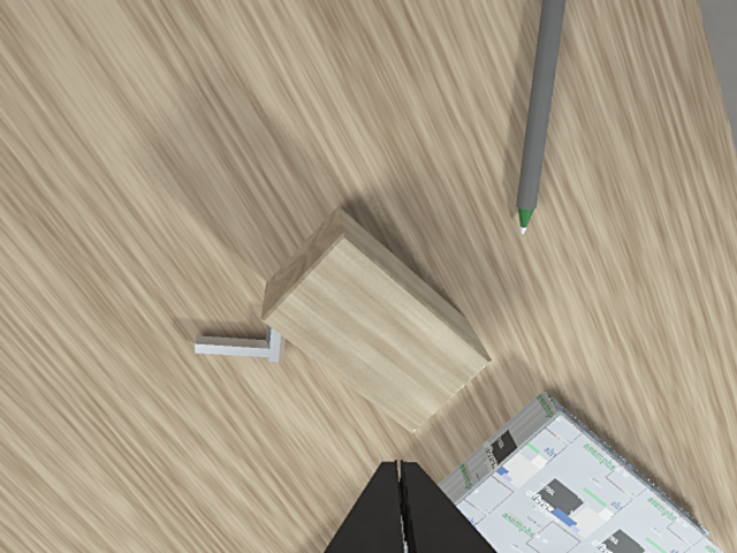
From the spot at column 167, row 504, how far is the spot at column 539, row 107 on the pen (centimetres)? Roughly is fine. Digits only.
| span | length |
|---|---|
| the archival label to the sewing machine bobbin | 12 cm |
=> 25
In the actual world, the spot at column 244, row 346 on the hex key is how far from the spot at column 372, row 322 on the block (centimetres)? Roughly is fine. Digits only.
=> 7
